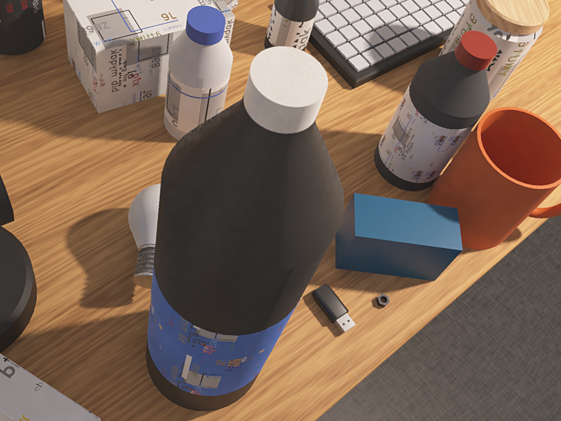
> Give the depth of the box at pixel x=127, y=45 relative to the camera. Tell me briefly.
About 55.2 cm.
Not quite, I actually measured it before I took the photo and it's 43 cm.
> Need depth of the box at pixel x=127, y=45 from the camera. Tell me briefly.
According to the information above, 43 cm.
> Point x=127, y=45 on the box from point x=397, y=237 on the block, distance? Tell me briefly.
21.2 cm
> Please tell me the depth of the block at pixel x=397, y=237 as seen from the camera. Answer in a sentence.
It's 41.2 cm away.
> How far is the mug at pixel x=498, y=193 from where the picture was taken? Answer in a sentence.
The camera is 42.1 cm from the mug at pixel x=498, y=193.
